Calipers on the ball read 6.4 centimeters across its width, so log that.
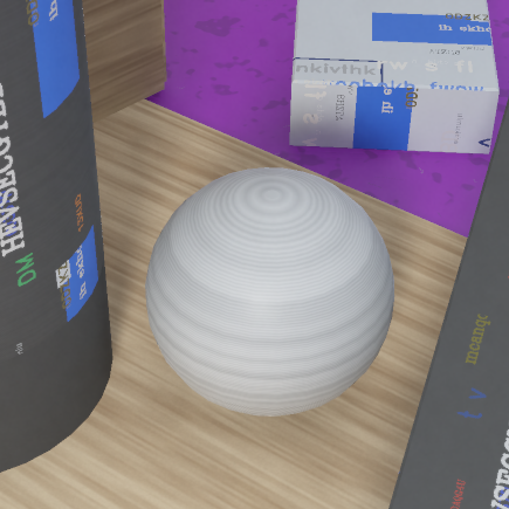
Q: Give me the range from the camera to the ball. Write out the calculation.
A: Actual size = 6.4 cm (from the question)
Endpoints: (145, 291), (393, 291)
Size in pixels = 393 − 145 = 248 px
Focal length ≈ 1320 px
Depth = focal length × actual size ÷ size in pixels = 1320 × 6.4 ÷ 248 = 34.1 cm
